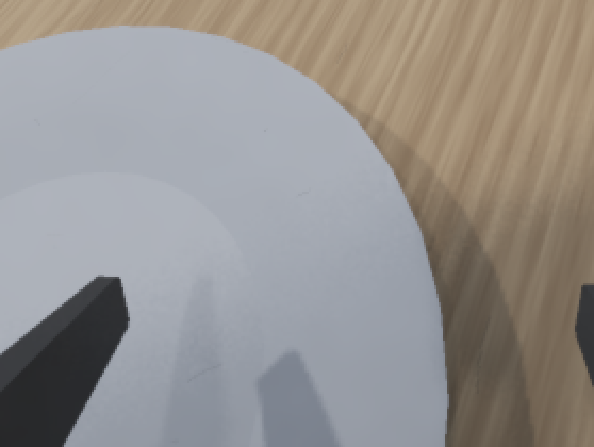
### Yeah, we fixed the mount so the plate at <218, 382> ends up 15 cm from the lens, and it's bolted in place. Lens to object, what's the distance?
15 cm

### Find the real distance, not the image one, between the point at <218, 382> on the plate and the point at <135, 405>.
2.2 cm

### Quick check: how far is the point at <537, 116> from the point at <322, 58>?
7.5 cm

